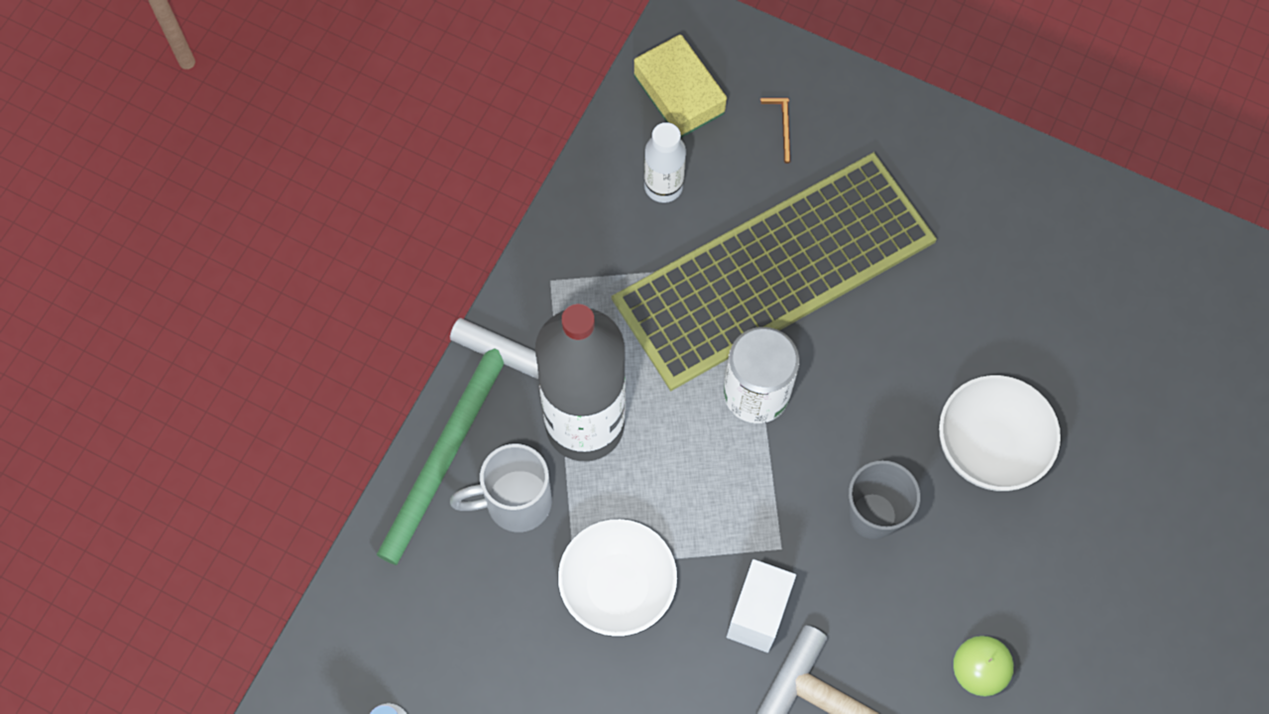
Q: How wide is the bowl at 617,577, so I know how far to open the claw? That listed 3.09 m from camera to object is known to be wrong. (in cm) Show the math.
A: Depth ≈ 173.5 cm
Opposite edges: (559, 577), (675, 577)
Apparent size = 675 - 559 = 116 px
Focal length ≈ 1640 px
Physical size = depth · apparent size / focal length = 173.5 · 116 / 1640 = 12.3 cm
